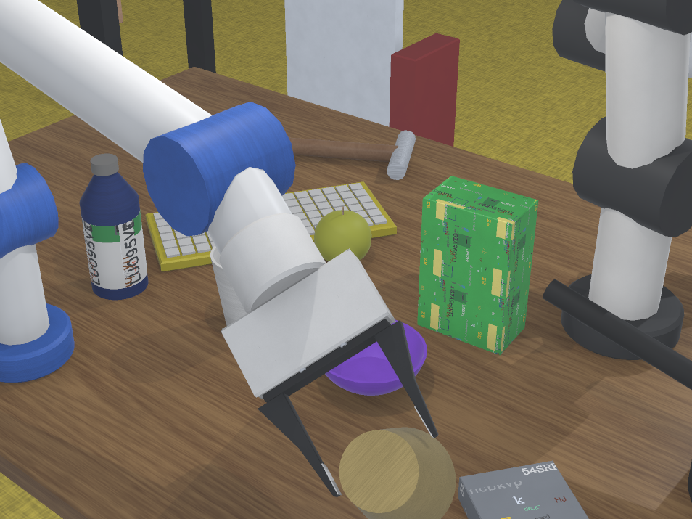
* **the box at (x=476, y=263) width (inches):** 5
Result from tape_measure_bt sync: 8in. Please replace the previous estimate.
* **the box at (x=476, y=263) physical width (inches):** 8
